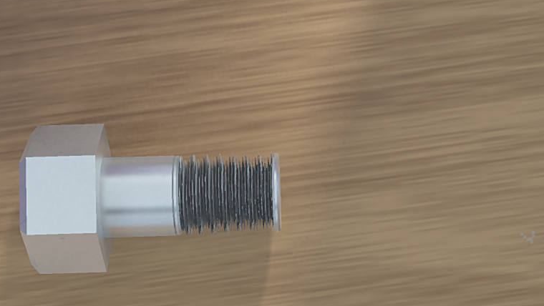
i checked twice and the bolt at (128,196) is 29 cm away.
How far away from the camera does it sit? The answer is 29 cm.
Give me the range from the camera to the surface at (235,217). Depth: 30 cm.
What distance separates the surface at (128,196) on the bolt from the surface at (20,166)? It comes to 2 cm.
